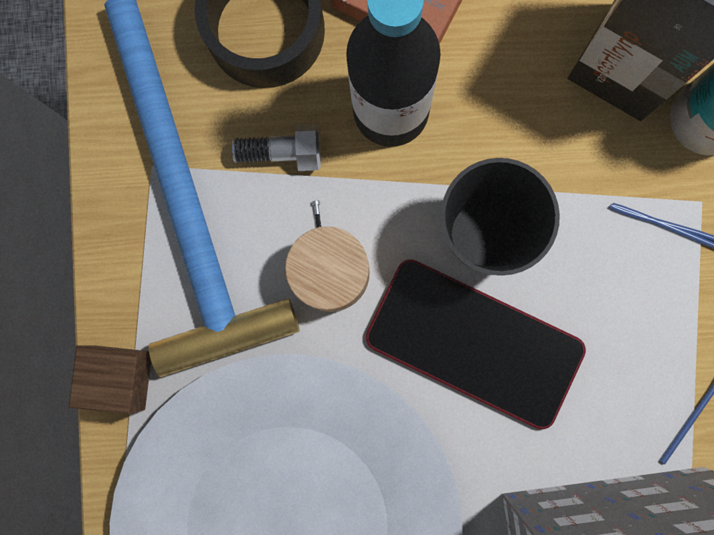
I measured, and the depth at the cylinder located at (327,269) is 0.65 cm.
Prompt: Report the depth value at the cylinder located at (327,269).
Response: About 0.653m, going by the photo. Is 0.65 cm a typo?

